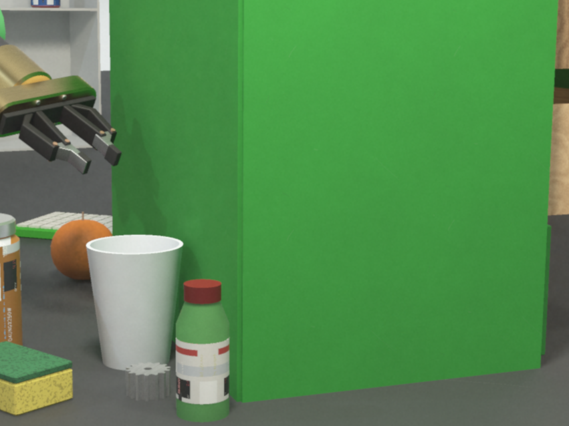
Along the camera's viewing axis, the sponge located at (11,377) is 37.6 inches out.
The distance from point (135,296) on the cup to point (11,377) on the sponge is 5.8 inches.
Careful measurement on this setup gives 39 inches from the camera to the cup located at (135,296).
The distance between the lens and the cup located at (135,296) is 39 inches.
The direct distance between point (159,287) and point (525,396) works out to 12.2 inches.
